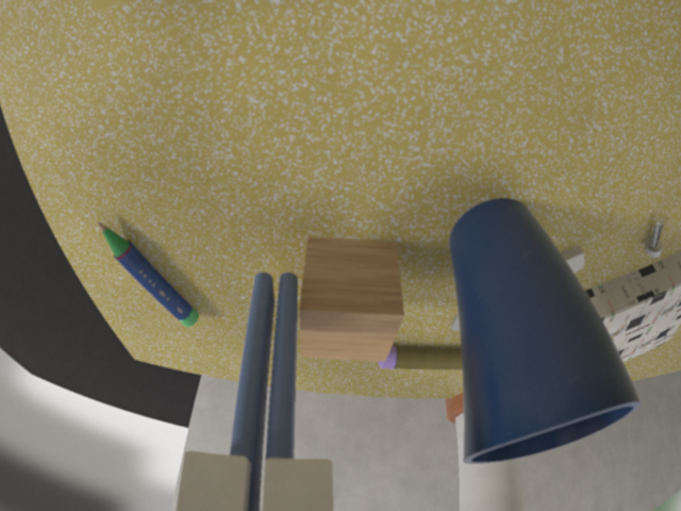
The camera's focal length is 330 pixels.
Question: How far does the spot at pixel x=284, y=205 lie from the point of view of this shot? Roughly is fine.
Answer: The spot at pixel x=284, y=205 has a depth from the camera of 15 cm.

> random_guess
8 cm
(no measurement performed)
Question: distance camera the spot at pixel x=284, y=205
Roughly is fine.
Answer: Relative to the camera, the spot at pixel x=284, y=205 sits at a depth of 15 cm.

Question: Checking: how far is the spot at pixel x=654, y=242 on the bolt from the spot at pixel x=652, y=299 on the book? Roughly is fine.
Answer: The 3D distance between the spot at pixel x=654, y=242 on the bolt and the spot at pixel x=652, y=299 on the book comes to 5 cm.

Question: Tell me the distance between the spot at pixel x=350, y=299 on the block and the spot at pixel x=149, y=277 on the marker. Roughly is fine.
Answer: Measured in 3D, the distance from the spot at pixel x=350, y=299 on the block to the spot at pixel x=149, y=277 on the marker is 12 cm.

